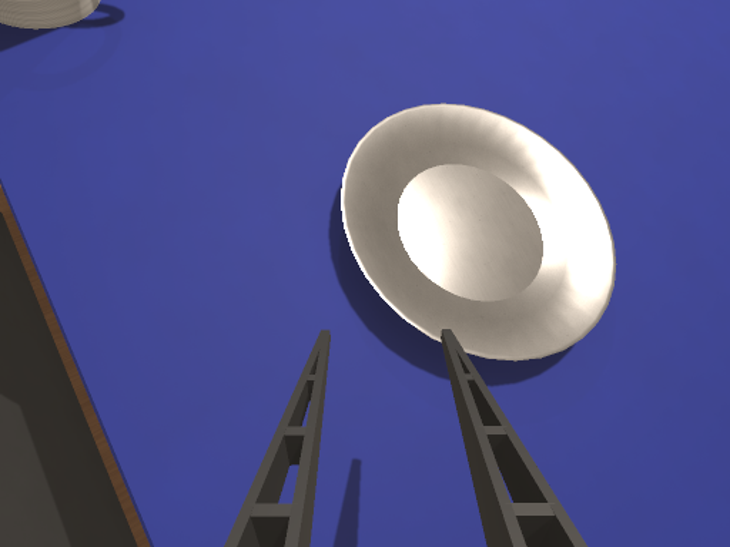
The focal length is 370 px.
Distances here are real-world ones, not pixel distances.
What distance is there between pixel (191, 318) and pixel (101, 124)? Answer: Straight line: 16.1 cm.
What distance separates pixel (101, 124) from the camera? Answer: 26.2 cm or so.
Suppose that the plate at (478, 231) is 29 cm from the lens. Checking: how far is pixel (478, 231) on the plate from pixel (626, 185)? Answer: 18 cm
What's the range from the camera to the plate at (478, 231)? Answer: You said it's 29 cm.
